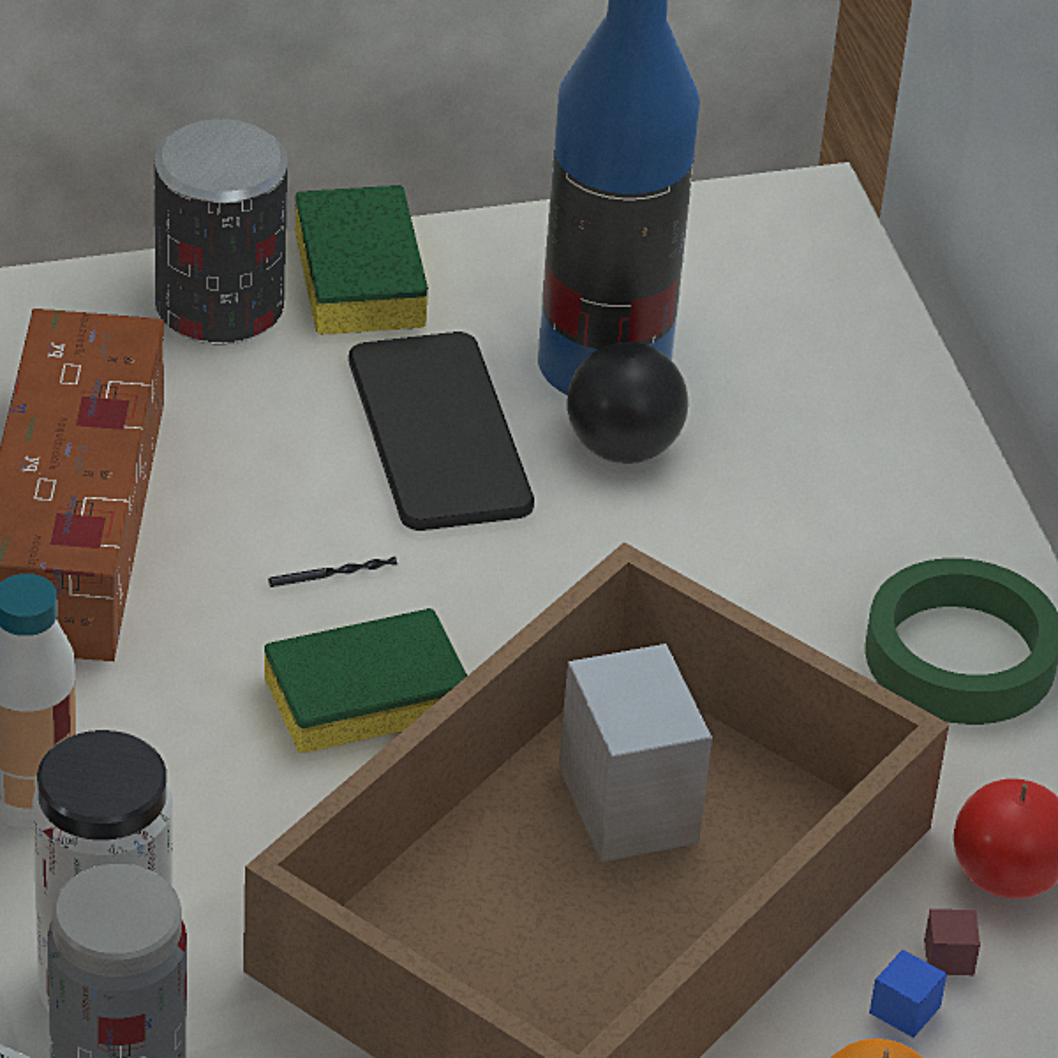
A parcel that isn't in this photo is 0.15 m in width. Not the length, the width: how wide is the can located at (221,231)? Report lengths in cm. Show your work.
Distance from the camera ≈ 232.4 cm
Endpoints: (156, 230), (284, 230)
Apparent size = 284 − 156 = 128 px
Focal length ≈ 4160 px
Physical size = distance from the camera × apparent size ÷ focal length = 232.4 × 128 ÷ 4160 = 7.2 cm
